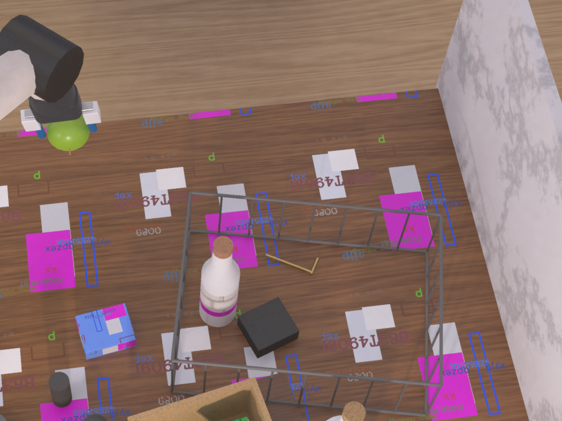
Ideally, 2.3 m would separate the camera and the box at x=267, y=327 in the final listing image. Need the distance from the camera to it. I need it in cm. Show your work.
Physical span ≈ 8.0 cm
Endpoints: (245, 338), (289, 316)
Apparent span = √((289 - 245)² + (338 - 316)²) = 49 px
Focal length ≈ 1310 px
Distance from the camera = focal length × physical span / apparent span = 1310 × 8.0 / 49 = 213.9 cm
